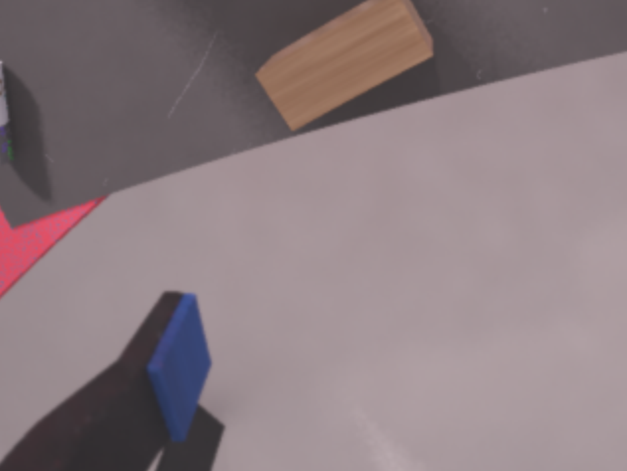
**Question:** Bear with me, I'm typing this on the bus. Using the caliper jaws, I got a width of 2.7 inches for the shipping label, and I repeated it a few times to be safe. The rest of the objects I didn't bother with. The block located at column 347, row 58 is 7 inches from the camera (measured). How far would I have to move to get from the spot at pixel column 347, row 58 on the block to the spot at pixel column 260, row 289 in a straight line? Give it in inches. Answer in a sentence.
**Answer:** Taking depth into account, the spot at pixel column 347, row 58 on the block and the spot at pixel column 260, row 289 are 38.9 inches apart.

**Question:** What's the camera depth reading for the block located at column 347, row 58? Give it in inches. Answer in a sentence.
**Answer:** The camera sees the block located at column 347, row 58 at a depth of 7 inches.

